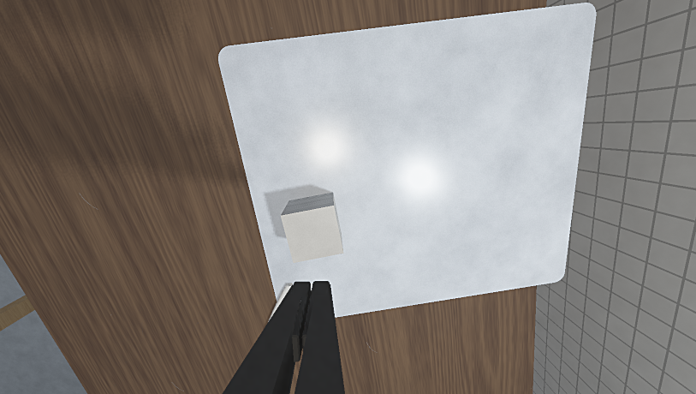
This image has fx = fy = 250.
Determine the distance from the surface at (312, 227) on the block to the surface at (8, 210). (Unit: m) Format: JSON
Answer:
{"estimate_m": 0.28}
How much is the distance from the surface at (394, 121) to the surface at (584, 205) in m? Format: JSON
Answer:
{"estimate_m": 0.53}
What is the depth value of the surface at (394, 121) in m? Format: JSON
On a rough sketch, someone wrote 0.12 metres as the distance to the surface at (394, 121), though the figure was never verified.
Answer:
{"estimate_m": 0.23}
